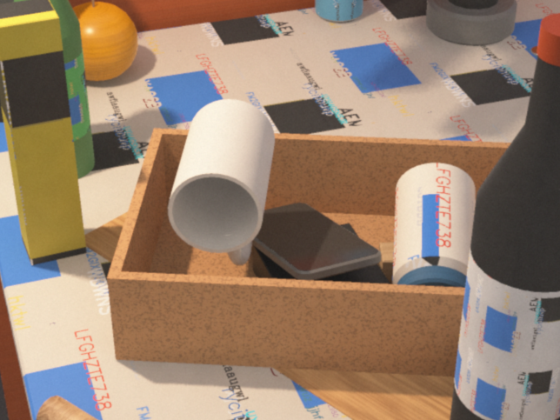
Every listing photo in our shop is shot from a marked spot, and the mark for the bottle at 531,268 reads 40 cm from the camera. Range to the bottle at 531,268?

40 cm

